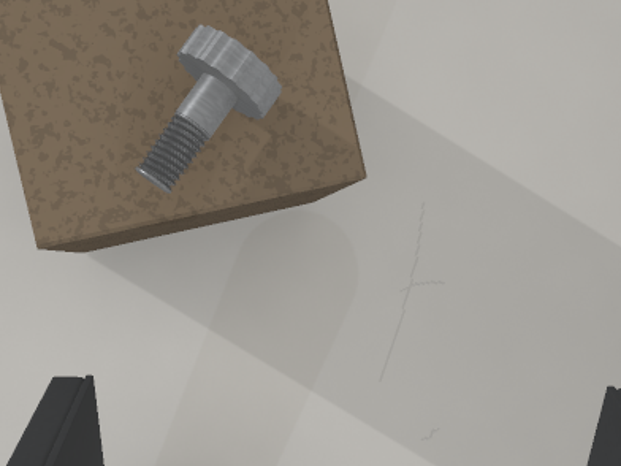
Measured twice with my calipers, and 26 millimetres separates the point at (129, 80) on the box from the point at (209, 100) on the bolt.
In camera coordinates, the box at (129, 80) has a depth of 171 millimetres.
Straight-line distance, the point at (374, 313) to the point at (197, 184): 109 millimetres.
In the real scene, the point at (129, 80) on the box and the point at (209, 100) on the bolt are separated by 26 millimetres, point to point.
